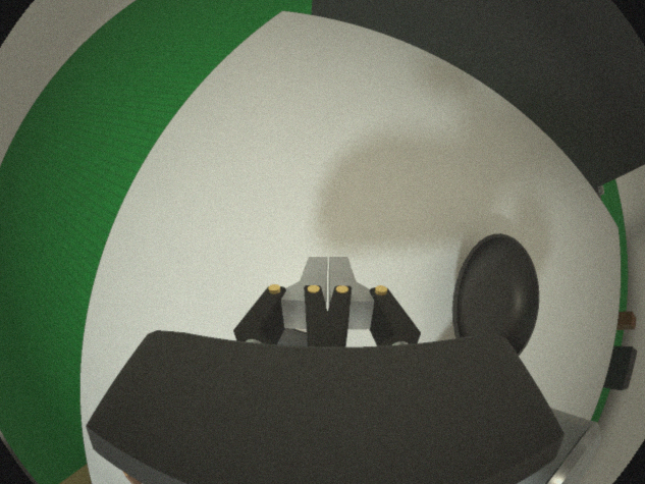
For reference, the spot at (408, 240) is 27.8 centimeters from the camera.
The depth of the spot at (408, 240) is 27.8 centimeters.
